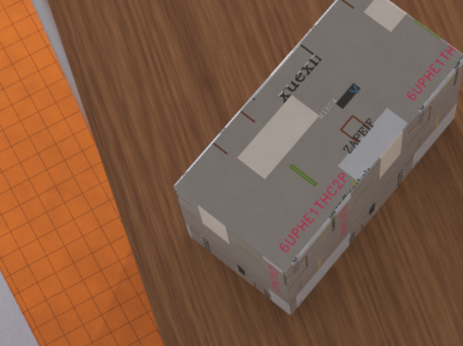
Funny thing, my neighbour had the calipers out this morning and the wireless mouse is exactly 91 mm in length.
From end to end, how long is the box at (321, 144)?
around 143 mm

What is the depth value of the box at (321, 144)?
around 687 mm

